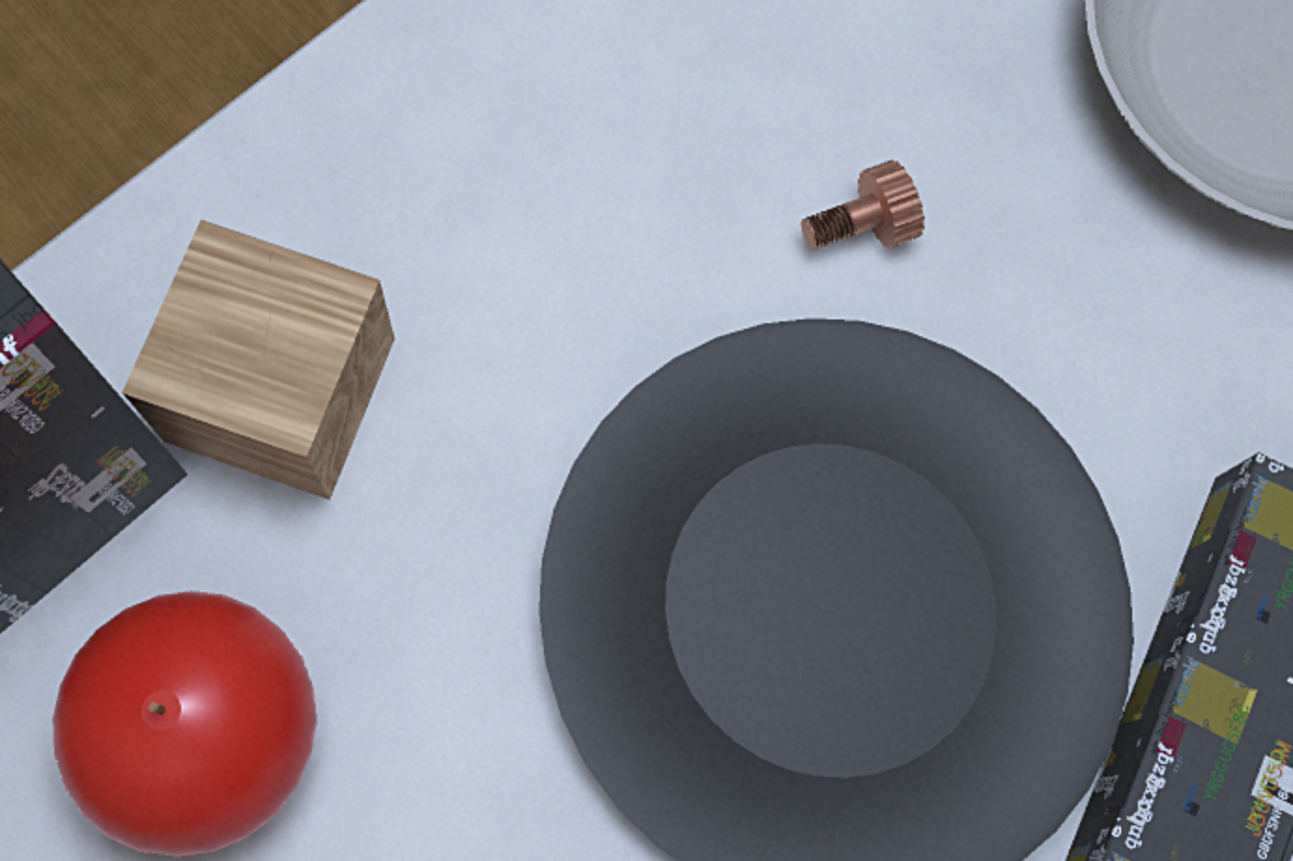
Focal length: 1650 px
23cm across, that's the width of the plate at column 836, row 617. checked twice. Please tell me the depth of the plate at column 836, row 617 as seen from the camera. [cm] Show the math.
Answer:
True span = 23.0 cm (given)
Endpoints: (621, 402), (1053, 834)
Span in pixels = √((1053 - 621)² + (834 - 402)²) = 611 px
Distance = focal length × true span / span in pixels = 1650 × 23.0 / 611 = 62.1 cm
